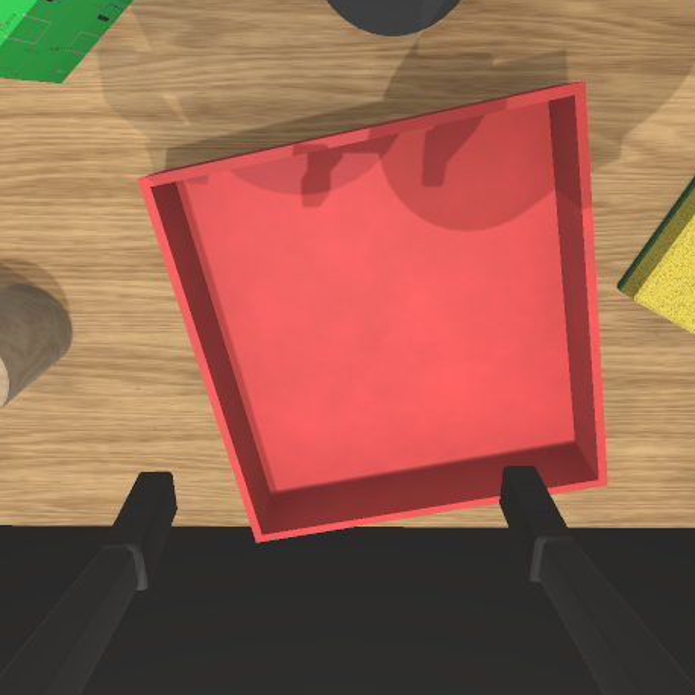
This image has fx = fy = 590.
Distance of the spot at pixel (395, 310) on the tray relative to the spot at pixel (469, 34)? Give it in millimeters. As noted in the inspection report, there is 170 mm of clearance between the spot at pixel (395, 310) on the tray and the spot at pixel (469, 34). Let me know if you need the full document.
170
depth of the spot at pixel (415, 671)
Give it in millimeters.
816
